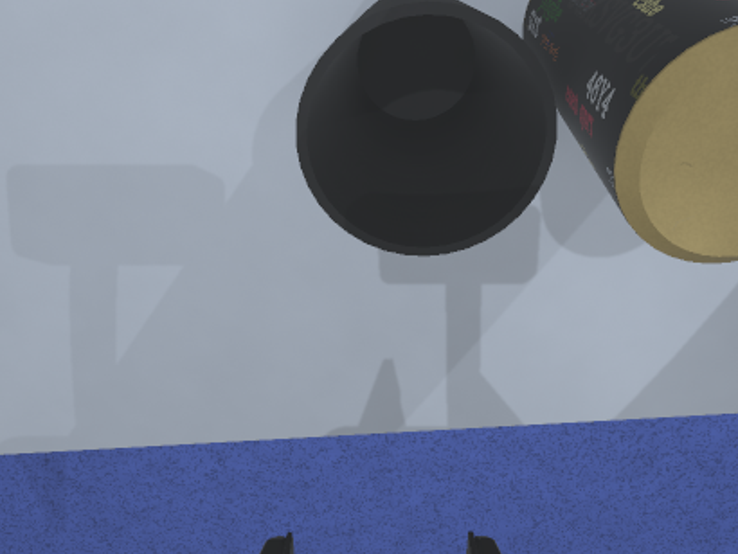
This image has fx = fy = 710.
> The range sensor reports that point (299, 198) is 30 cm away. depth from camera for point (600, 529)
170.7 cm.
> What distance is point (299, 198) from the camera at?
30 cm.
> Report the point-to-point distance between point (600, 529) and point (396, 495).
51.5 cm.
